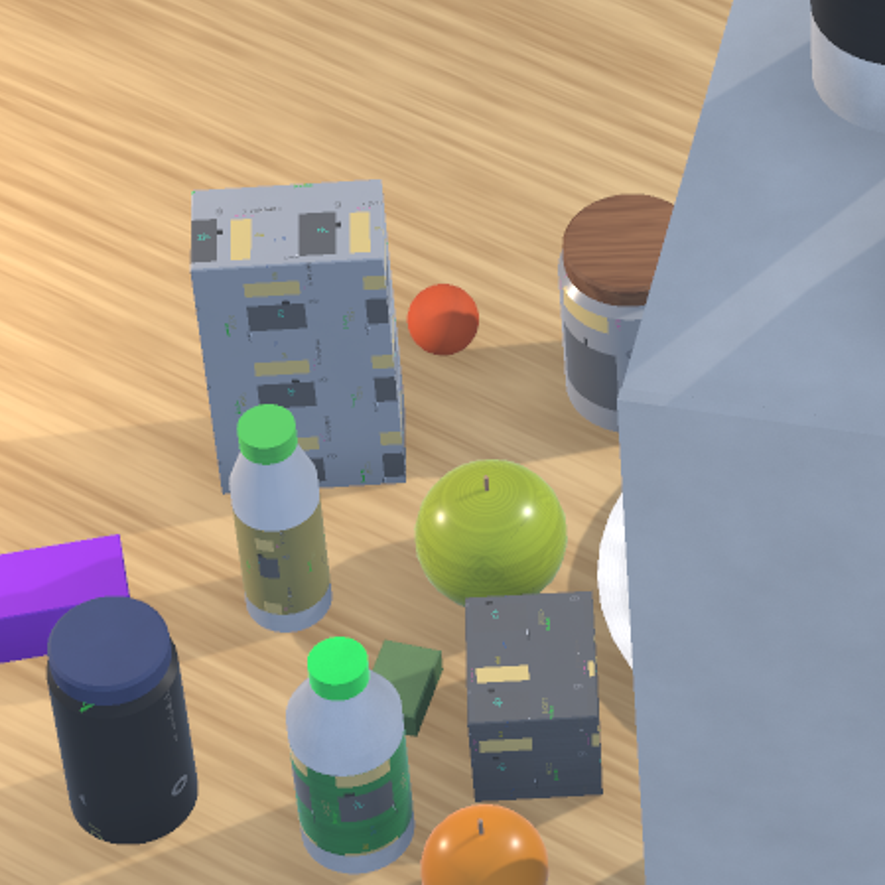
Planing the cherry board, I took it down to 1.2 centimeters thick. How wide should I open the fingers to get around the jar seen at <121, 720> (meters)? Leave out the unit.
0.06
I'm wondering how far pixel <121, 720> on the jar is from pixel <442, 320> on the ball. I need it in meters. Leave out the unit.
0.37
